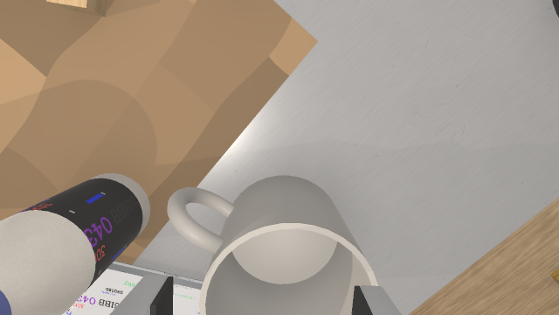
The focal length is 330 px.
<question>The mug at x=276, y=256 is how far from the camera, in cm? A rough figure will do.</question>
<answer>Roughly 25 centimeters</answer>
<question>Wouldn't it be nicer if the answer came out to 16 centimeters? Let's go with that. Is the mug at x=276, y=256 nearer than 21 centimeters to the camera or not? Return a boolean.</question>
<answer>False</answer>
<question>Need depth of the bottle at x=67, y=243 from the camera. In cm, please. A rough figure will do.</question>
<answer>Roughly 15 centimeters</answer>
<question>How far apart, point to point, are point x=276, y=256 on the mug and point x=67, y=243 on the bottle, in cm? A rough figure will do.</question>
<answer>Roughly 14 centimeters</answer>
